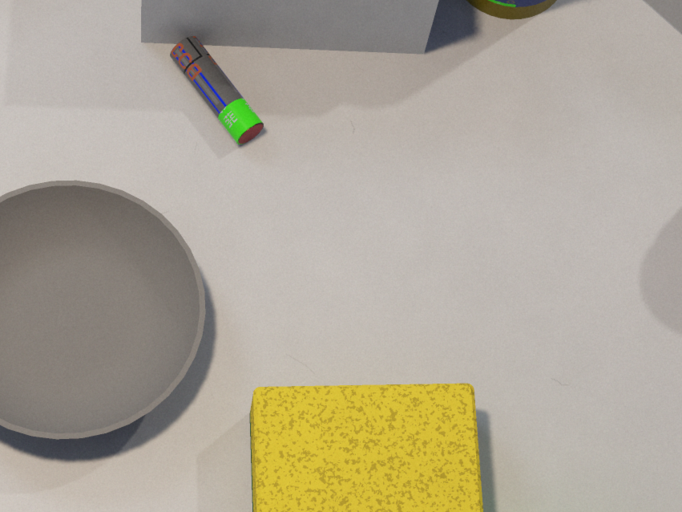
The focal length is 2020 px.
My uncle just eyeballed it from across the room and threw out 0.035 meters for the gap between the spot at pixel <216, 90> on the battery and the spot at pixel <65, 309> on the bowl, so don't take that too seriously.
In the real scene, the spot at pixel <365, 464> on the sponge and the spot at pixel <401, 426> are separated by 0.028 meters, point to point.
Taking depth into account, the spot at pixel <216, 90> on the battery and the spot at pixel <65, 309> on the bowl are 0.148 meters apart.
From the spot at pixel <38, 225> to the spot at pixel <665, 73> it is 0.371 meters.
